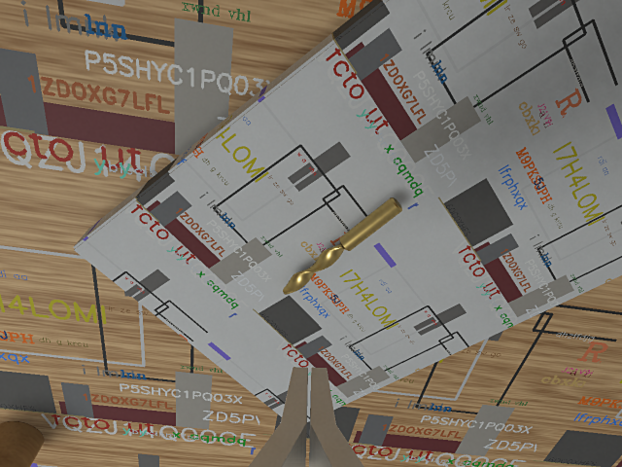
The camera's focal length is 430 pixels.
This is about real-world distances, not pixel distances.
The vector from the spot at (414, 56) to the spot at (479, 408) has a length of 8.7in.
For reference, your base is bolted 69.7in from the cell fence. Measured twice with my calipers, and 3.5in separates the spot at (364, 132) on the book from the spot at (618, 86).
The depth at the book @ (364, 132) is 6.3in.
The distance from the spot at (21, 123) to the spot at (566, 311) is 10.6in.
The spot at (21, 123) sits 6.9in from the camera.
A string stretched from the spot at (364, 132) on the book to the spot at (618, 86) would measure 3.5in.
